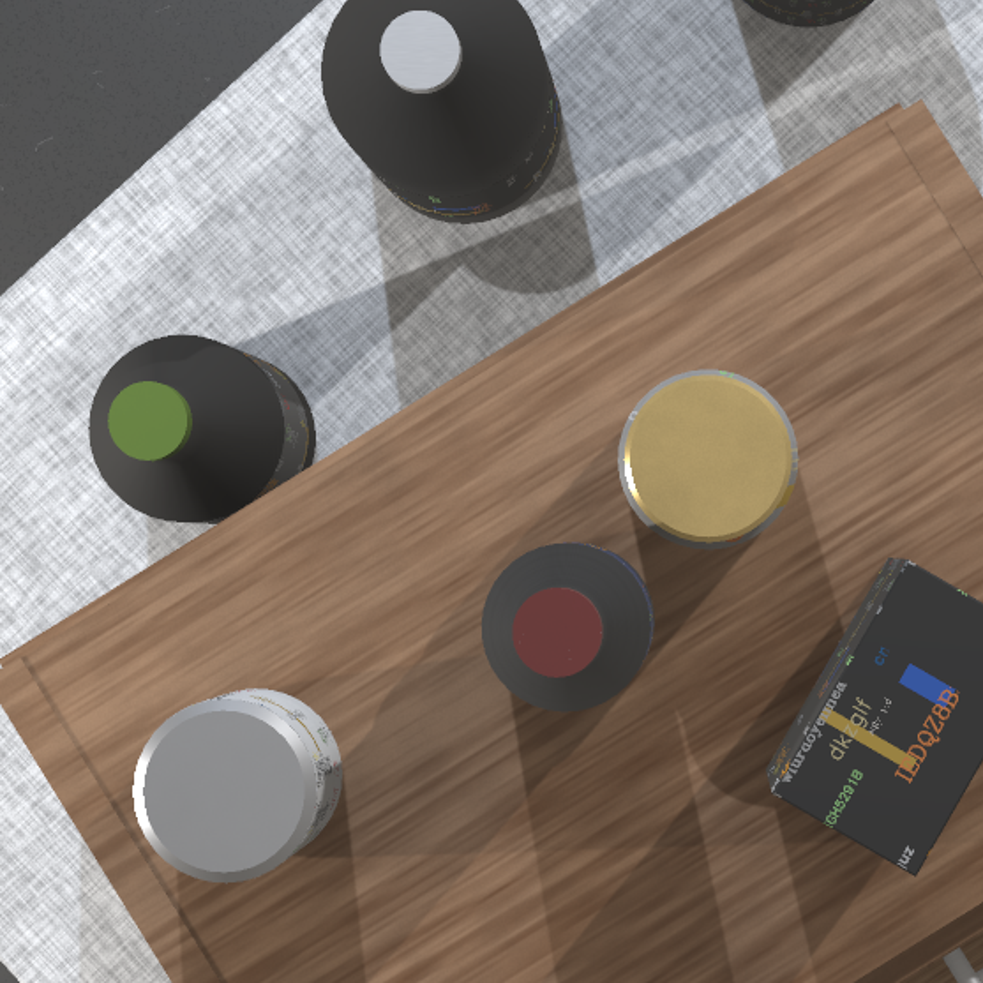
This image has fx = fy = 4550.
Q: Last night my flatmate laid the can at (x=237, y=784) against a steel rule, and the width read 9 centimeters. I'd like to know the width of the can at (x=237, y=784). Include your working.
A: Real size ~ 9.0 cm, as given
So the width is 9.0 cm.
